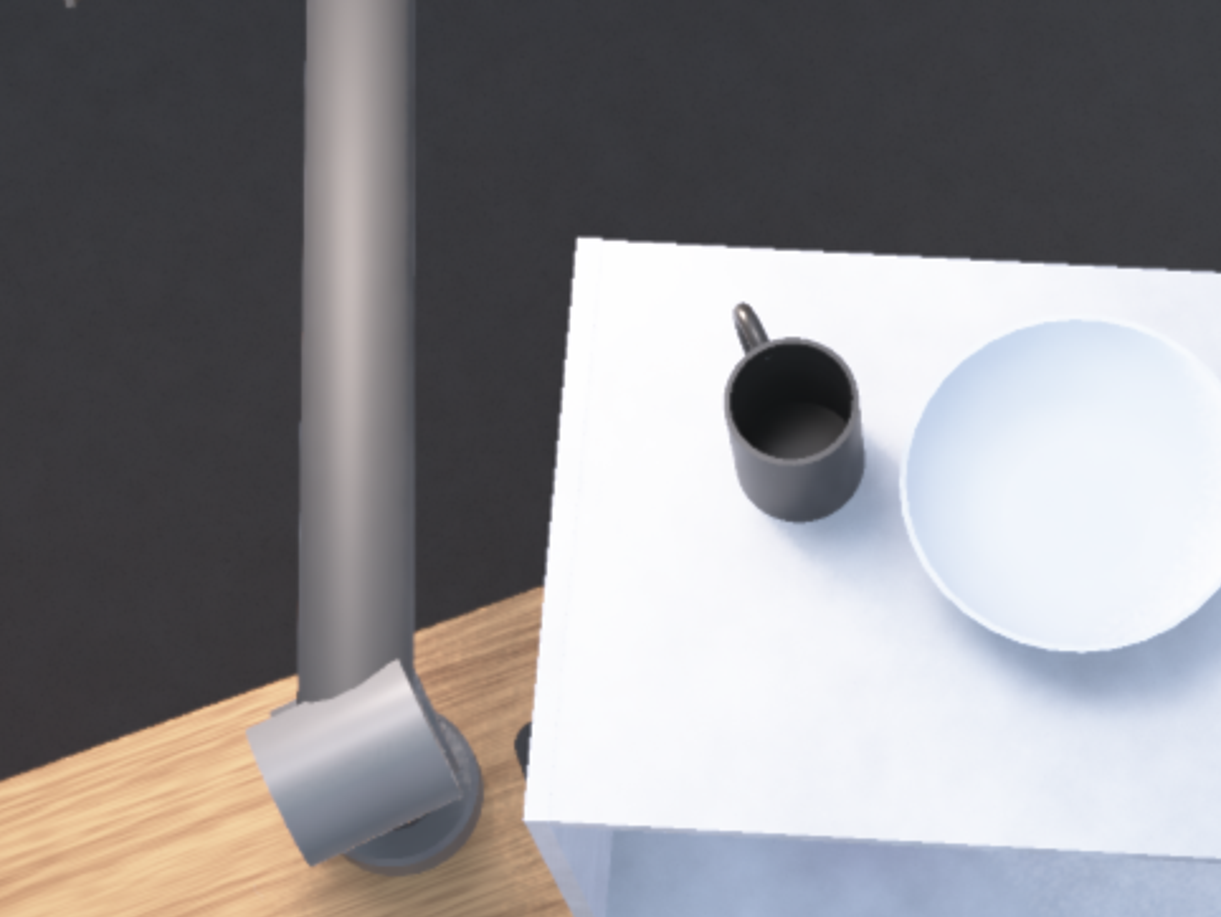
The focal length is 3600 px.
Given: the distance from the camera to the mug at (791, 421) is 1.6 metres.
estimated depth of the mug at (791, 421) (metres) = 1.6
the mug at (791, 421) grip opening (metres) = 0.06
